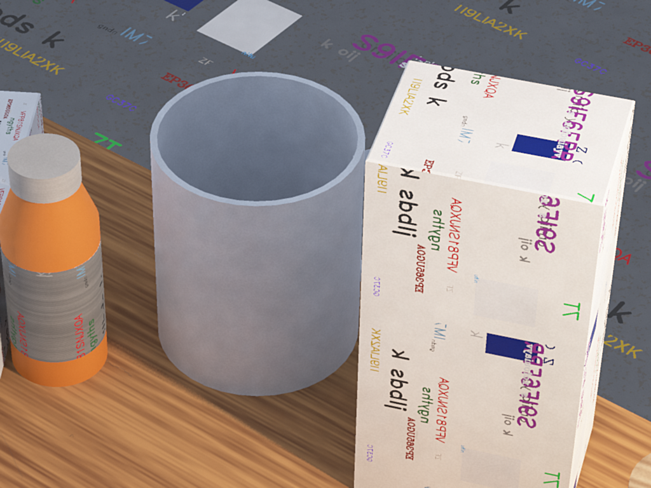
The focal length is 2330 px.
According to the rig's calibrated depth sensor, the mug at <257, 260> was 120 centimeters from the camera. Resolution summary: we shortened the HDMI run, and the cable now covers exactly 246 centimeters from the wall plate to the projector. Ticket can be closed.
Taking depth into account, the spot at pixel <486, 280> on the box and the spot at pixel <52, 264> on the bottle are 24.6 centimeters apart.
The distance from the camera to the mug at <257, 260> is 120 centimeters.
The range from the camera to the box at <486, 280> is 109.5 centimeters.
